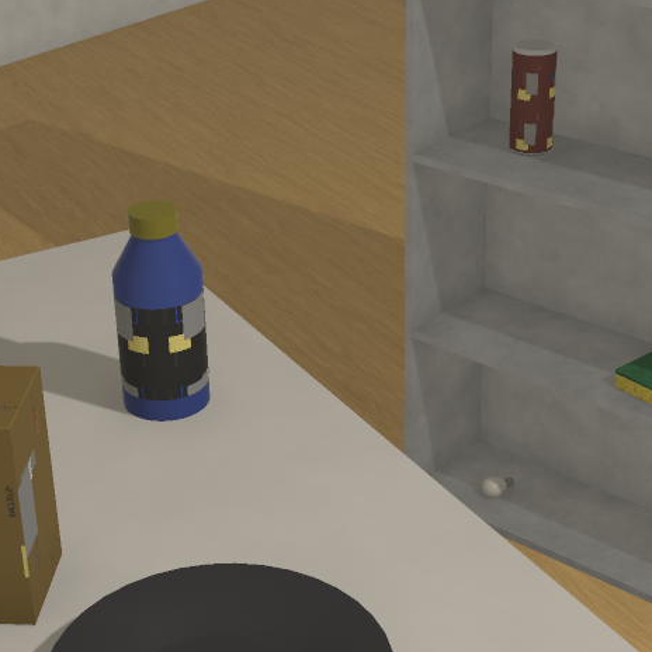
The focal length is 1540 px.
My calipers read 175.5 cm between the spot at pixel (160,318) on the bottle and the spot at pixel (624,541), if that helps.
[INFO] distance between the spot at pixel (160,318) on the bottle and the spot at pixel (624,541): 175.5 cm
